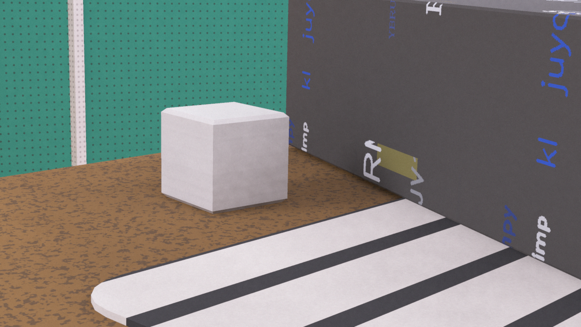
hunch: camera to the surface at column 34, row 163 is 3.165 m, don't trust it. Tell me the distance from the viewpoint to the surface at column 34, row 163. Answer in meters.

3.1 m.

